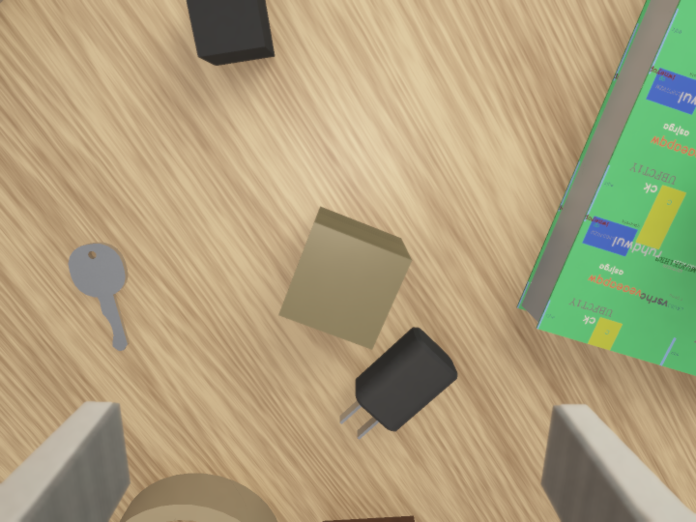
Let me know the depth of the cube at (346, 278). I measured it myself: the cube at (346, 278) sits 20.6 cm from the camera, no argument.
20.6 cm.

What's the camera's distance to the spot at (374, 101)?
22.9 cm.

